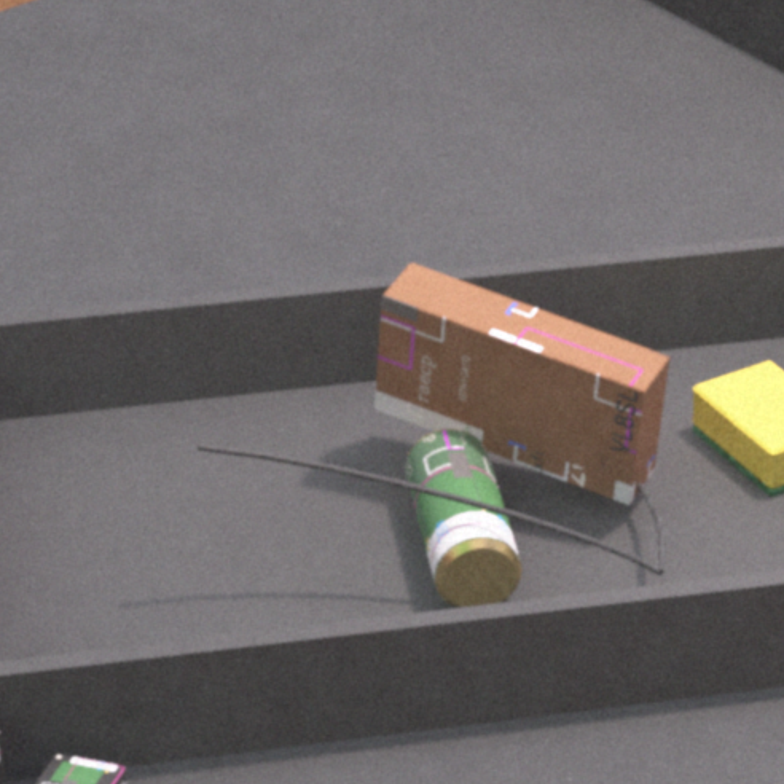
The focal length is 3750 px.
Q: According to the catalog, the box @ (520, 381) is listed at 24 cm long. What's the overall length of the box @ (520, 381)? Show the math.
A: Actual span ≈ 24.0 cm (your figure)
There's nothing to calculate: the length is 24.0 cm.
